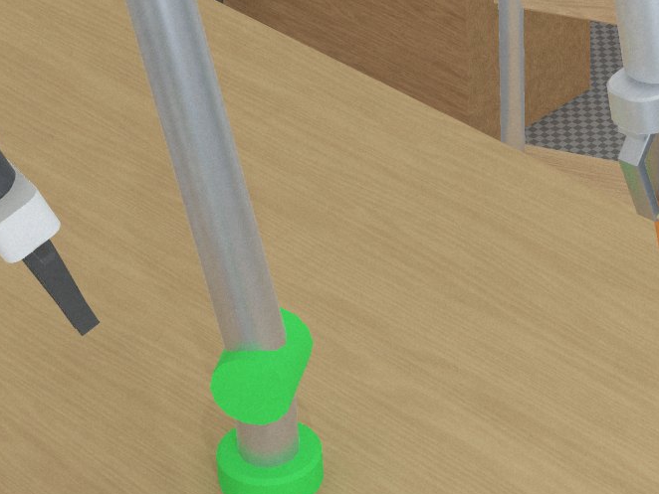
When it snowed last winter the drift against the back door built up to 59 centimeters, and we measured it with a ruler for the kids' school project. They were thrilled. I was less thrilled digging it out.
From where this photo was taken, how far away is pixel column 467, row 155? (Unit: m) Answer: about 2.71 meters
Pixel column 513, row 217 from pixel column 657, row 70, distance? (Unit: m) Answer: about 0.67 meters
